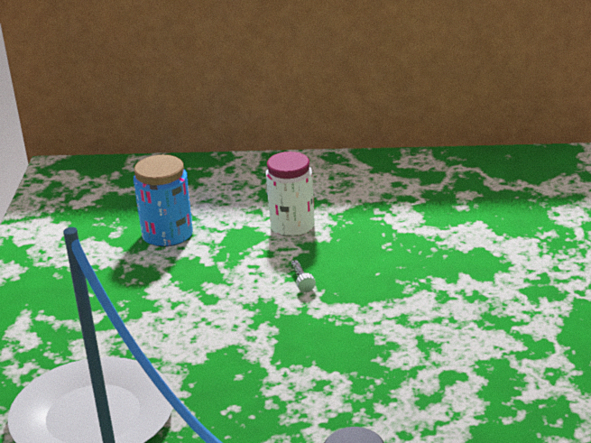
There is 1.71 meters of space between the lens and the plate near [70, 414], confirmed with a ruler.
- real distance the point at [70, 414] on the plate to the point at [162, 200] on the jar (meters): 0.44
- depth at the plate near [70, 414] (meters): 1.71
